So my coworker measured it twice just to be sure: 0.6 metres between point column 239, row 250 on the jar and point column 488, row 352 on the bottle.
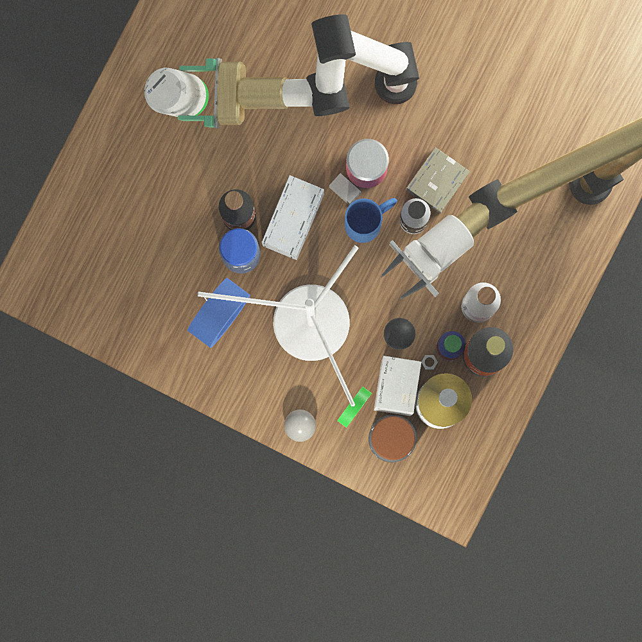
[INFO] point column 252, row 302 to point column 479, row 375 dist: 0.7 metres
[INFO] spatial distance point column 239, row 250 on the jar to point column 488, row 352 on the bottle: 0.6 metres
